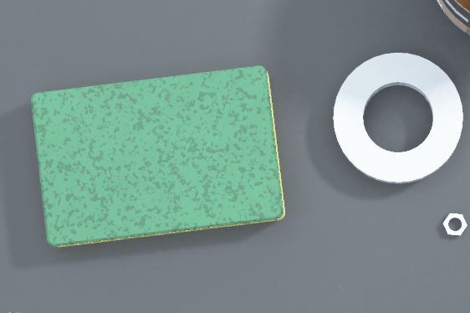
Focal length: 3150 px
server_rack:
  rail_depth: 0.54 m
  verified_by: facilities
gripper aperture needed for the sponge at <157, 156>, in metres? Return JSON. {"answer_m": 0.07}
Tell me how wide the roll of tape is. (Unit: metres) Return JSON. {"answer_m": 0.06}
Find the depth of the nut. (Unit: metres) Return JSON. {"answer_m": 1.44}
